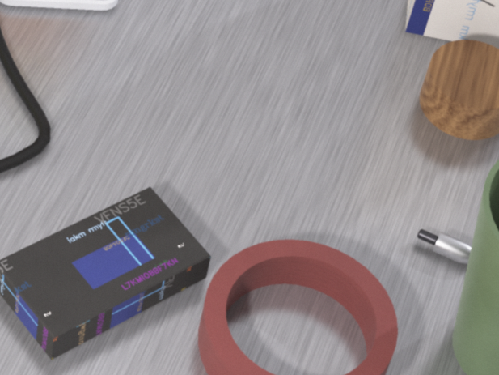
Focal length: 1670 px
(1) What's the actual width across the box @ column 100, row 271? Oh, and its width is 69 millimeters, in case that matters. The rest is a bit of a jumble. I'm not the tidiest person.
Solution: You said it's 69 millimeters.
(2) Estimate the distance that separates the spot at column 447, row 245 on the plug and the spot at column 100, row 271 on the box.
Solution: 232 millimeters
